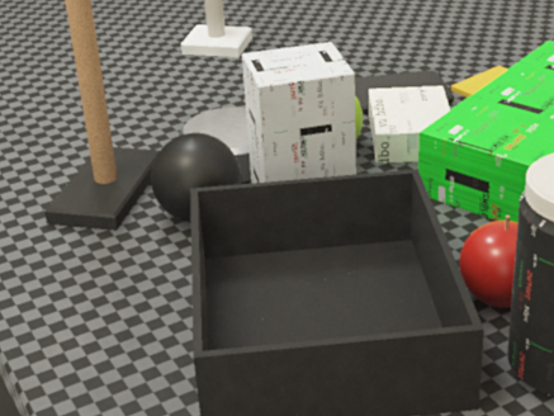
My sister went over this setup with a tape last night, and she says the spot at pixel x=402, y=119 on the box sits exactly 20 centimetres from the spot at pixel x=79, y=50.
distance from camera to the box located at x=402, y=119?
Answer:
62.9 centimetres
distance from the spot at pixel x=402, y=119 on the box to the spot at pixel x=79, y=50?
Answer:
20 centimetres
